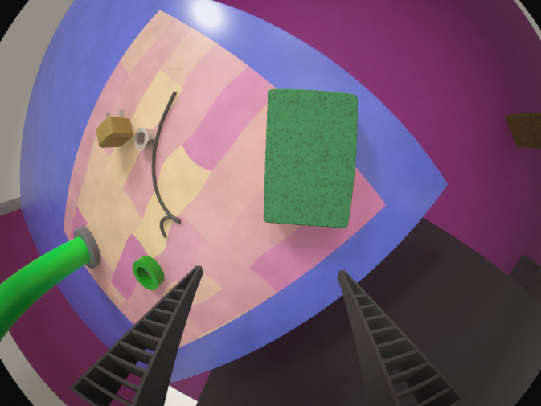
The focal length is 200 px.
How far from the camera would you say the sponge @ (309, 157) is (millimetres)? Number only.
148
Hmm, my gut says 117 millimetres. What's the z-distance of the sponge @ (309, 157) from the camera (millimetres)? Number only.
148
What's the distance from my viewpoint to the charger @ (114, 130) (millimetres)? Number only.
171
